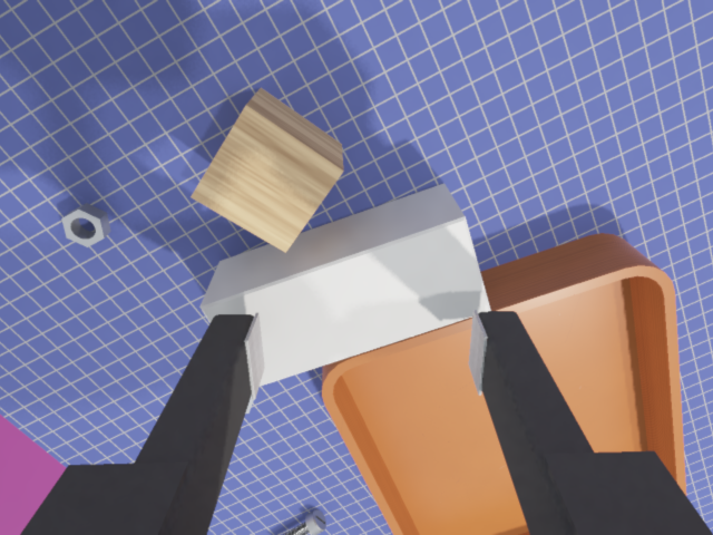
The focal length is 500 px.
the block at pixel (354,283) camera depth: 16.9 centimeters
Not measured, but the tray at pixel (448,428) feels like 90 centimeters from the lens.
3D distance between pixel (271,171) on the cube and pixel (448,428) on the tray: 16 centimeters
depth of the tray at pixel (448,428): 24.7 centimeters
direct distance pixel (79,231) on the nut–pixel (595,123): 19.5 centimeters
